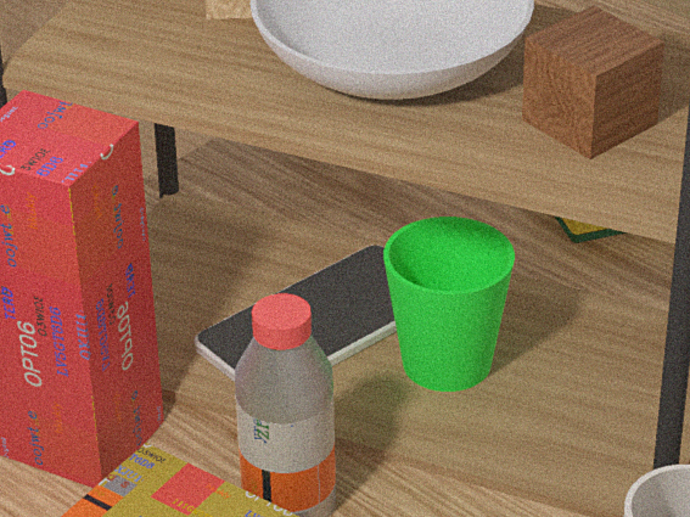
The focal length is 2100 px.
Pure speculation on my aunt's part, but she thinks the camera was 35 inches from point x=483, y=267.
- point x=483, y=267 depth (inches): 48.2
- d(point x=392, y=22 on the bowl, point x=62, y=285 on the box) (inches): 9.5
